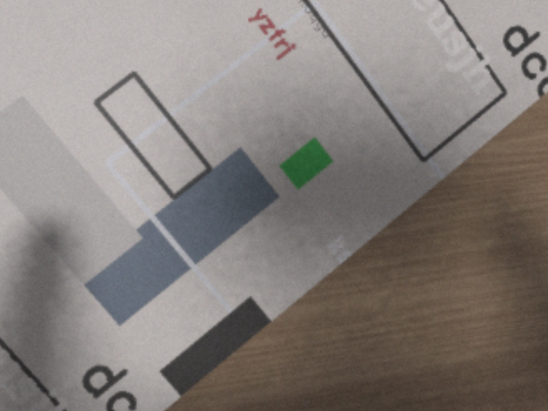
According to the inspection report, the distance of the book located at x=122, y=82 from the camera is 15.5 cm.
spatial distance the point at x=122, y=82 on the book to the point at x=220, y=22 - 2.8 cm
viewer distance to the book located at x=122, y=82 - 15.5 cm
